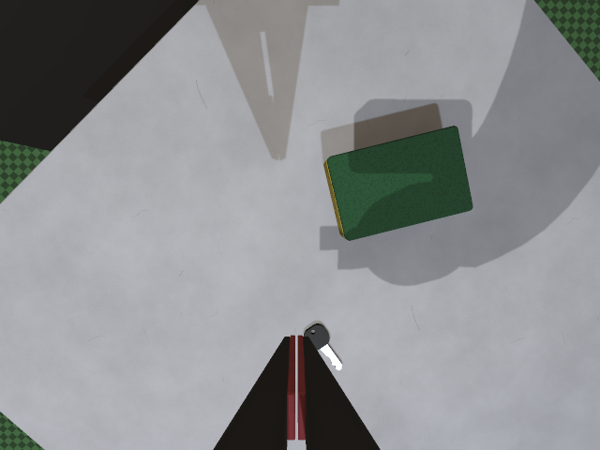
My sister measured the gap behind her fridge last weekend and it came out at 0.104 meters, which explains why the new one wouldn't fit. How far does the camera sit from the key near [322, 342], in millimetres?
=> ~234 millimeters
